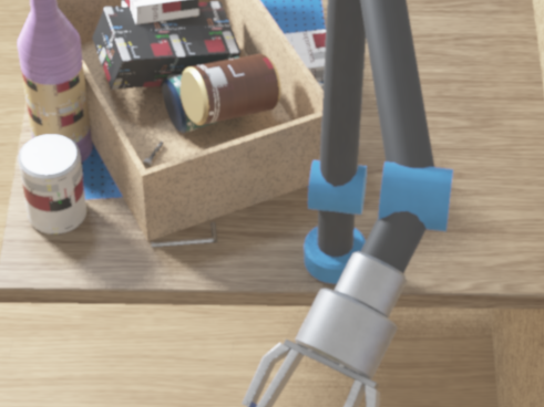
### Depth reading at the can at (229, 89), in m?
2.12 meters

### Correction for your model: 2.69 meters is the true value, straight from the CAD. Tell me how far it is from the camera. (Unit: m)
2.69 meters

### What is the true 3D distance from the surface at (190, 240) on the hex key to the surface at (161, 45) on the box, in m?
0.35 meters

